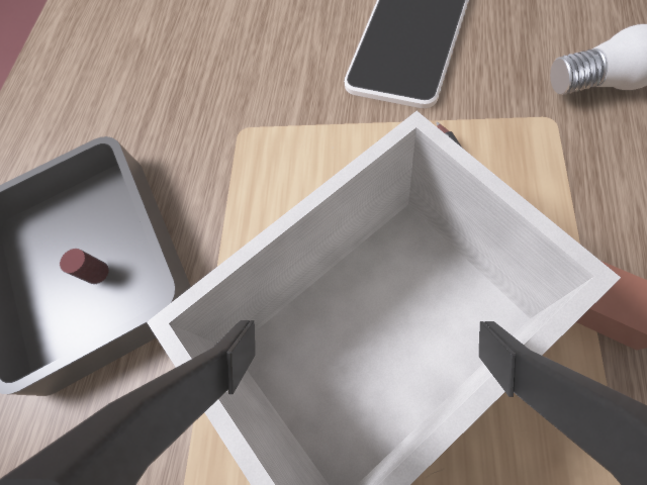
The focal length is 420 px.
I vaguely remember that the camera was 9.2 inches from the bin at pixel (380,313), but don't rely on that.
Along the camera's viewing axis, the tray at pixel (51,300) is 11.6 inches out.
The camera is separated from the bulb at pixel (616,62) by 10.7 inches.
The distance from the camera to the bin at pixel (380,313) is 10.2 inches.
